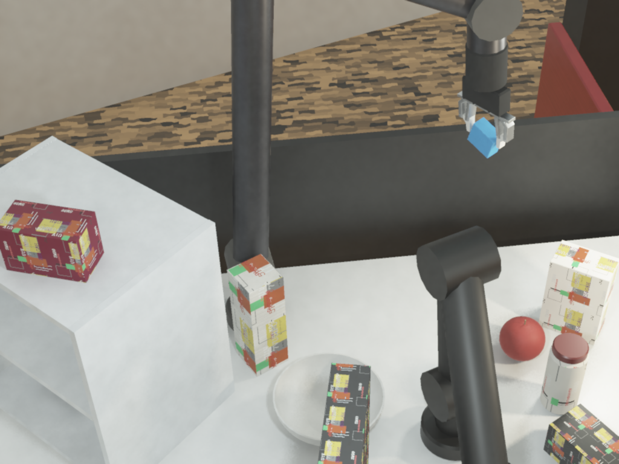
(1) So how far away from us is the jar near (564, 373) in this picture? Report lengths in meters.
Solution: 1.55
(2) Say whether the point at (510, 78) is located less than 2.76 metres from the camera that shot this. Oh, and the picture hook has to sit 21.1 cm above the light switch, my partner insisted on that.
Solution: No.
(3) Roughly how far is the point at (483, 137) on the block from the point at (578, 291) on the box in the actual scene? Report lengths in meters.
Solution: 0.31
